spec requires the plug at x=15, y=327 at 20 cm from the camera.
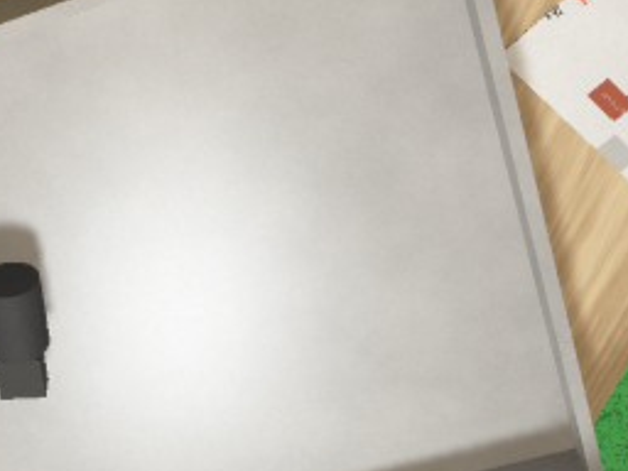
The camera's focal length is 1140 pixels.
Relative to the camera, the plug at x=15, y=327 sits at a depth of 33 cm.
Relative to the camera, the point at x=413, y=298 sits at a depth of 36 cm.
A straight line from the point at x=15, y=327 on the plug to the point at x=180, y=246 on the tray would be 6 cm long.
